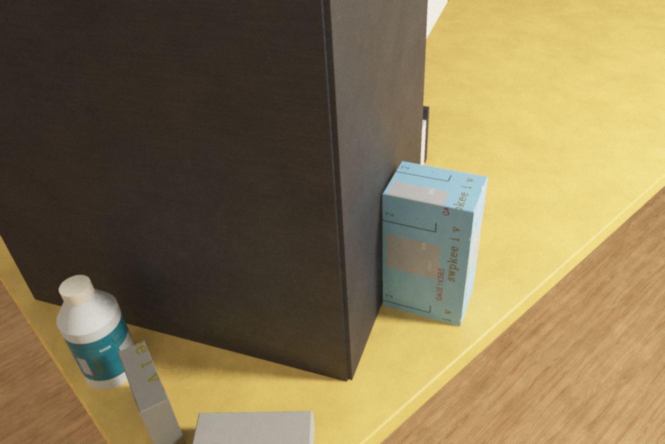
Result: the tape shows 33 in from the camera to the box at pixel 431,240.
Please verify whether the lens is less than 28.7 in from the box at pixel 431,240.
No

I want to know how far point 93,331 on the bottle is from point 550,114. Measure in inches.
44.1 in

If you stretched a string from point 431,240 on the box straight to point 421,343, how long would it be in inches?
6.8 in

